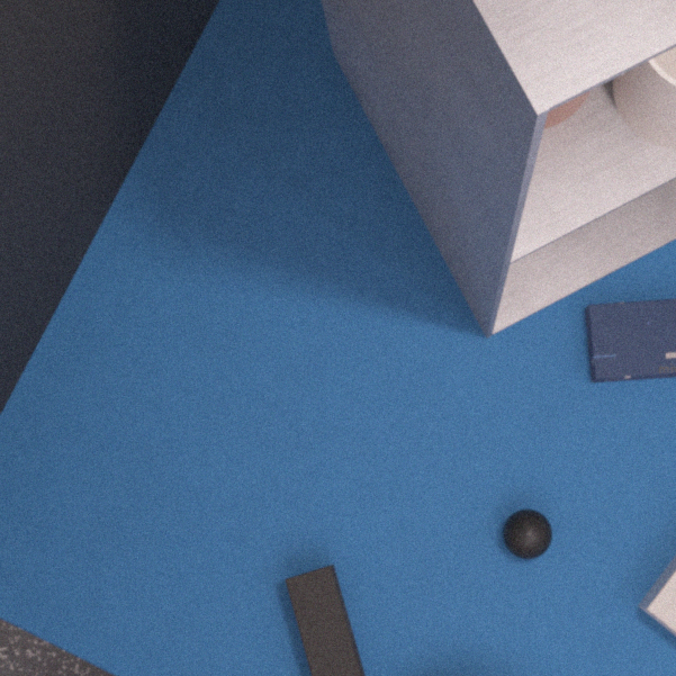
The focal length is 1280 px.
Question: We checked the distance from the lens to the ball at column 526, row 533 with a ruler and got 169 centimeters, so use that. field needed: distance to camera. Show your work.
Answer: Distance from the camera = 169.0 cm (from the question)
So the depth is 169.0 cm.
